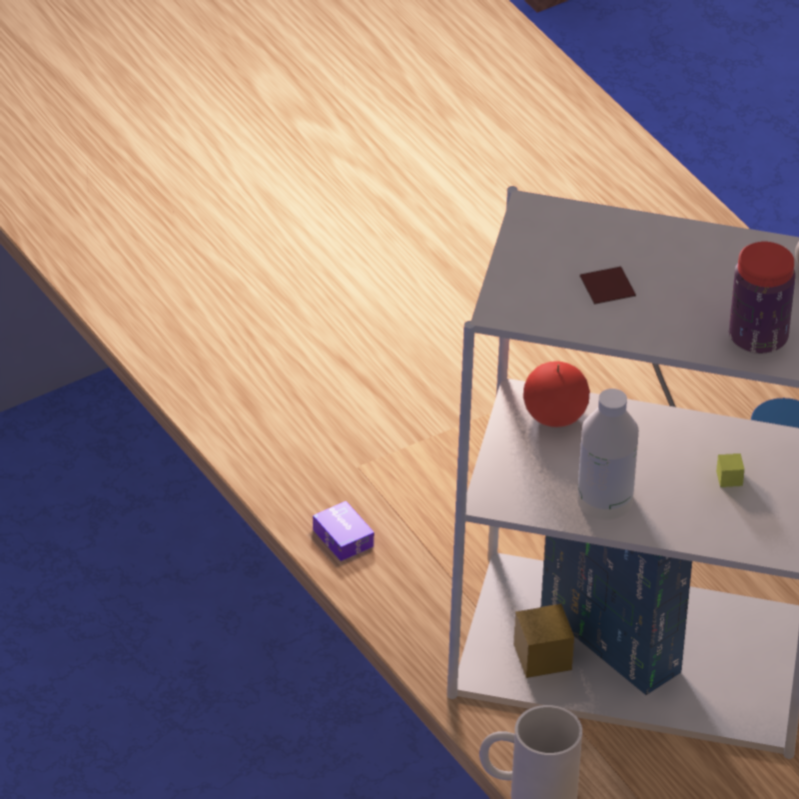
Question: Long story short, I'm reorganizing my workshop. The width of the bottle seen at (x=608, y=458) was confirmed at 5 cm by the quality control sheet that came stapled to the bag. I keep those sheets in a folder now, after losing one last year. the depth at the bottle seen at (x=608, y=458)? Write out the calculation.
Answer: Physical size = 5.0 cm (from the question)
Endpoints: (580, 451), (637, 456)
Apparent size = √((637 - 580)² + (456 - 451)²) = 57 px
Focal length ≈ 4470 px
Depth = focal length · physical size / apparent size = 4470 · 5.0 / 57 = 392.1 cm
